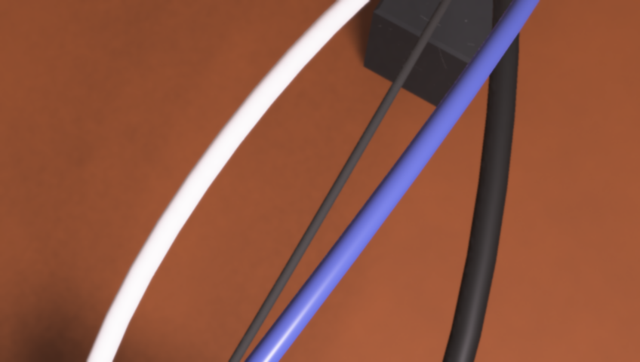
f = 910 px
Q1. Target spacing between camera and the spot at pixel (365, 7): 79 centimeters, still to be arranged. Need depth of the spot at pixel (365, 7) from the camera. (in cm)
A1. approximately 57 centimeters

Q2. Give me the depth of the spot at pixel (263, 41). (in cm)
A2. approximately 57 centimeters

